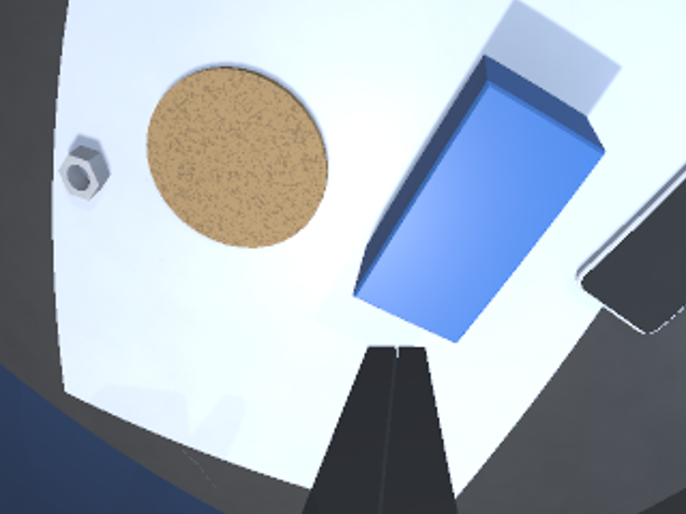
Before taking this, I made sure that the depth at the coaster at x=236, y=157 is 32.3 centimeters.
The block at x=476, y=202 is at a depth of 25.7 centimeters.
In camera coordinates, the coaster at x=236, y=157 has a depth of 32.3 centimeters.
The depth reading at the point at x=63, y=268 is 41.1 centimeters.
